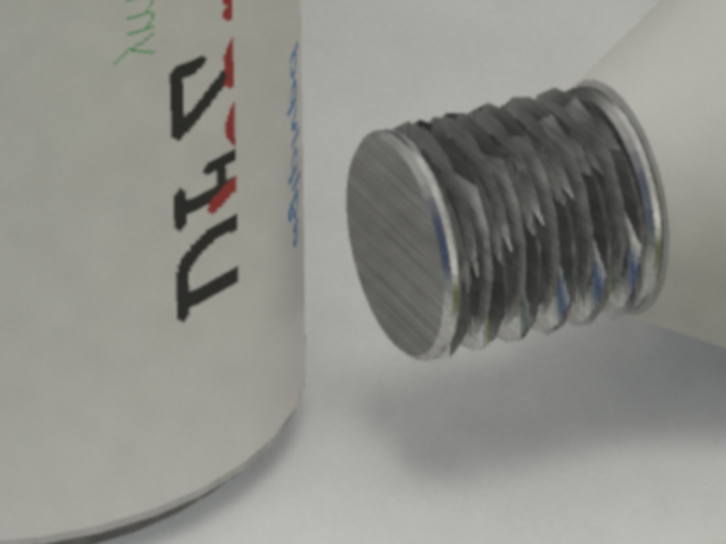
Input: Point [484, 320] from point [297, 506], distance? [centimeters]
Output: 2.9 cm
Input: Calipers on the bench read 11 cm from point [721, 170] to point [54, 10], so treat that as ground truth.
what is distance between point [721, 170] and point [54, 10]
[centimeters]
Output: 11 cm
